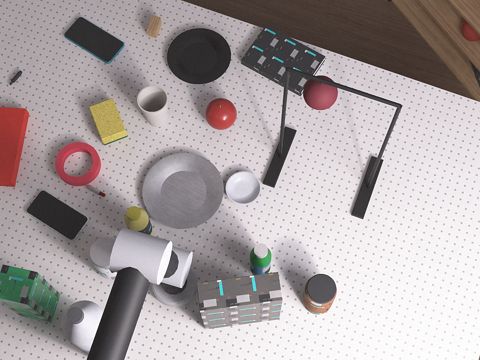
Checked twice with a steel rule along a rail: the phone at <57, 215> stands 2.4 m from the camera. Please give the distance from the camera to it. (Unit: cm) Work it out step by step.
Depth ≈ 240.0 cm (your figure)
So the depth is 240.0 cm.
